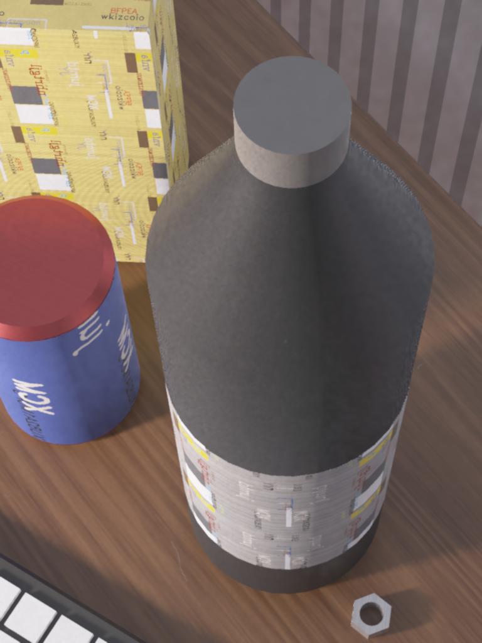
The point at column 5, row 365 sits 56.2 cm from the camera.
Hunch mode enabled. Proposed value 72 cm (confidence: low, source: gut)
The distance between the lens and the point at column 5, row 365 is 56.2 cm.
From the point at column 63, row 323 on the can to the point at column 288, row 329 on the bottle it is 16.9 cm.
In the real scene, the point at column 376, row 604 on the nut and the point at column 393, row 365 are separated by 21.2 cm, point to point.
